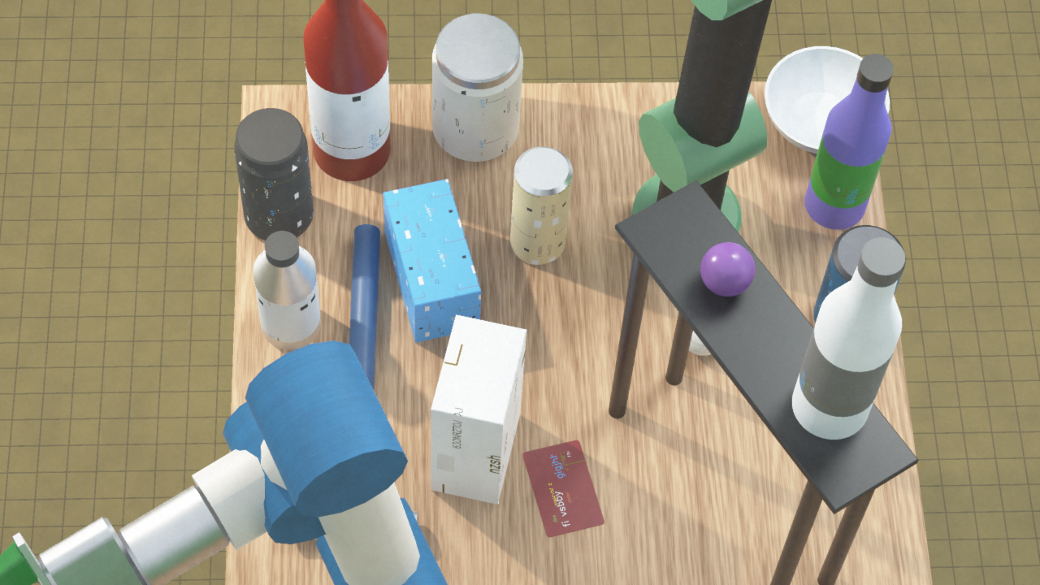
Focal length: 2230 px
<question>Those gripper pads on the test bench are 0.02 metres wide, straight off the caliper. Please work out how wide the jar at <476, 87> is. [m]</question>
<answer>0.08 metres.</answer>
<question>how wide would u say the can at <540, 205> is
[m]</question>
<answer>0.05 metres.</answer>
